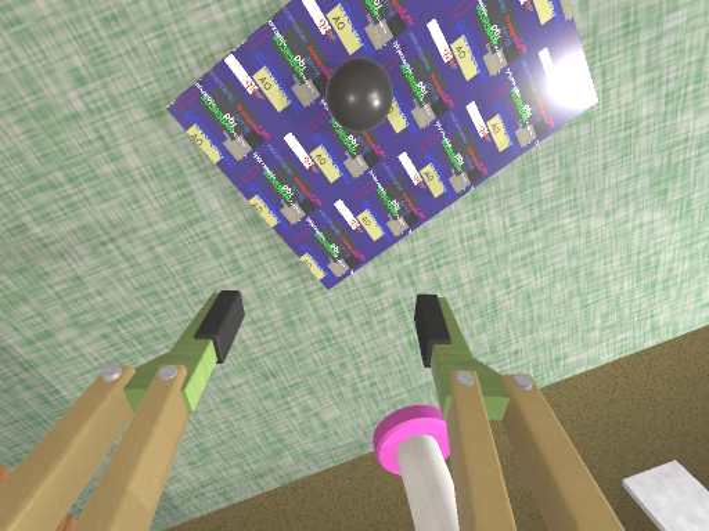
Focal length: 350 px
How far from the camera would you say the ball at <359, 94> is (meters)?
0.191 meters.

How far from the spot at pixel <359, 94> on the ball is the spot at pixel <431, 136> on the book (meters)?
0.074 meters.

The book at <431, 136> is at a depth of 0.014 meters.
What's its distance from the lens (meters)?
About 0.245 meters, going by the photo. Is 0.014 meters a typo?

